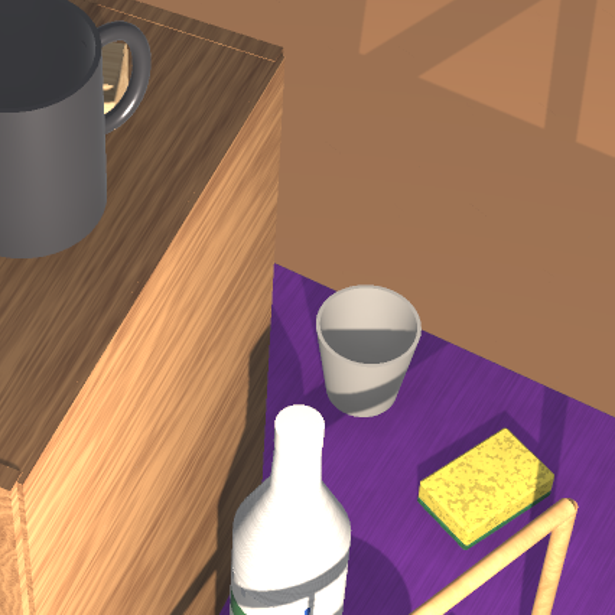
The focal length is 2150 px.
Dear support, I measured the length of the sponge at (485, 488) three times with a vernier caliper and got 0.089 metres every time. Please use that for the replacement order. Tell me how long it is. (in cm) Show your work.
Physical size = 8.9 cm (as stated)
There's nothing to calculate: the length is 8.9 cm.
